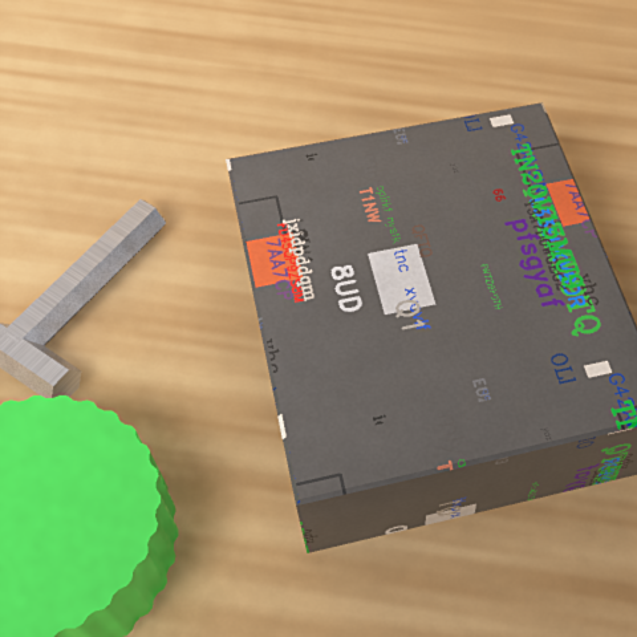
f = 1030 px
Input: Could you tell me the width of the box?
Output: Around 7.4 centimeters.
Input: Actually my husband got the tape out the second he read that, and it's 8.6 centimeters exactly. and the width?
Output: 8.6 centimeters.
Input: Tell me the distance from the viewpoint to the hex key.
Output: Around 27.5 centimeters.
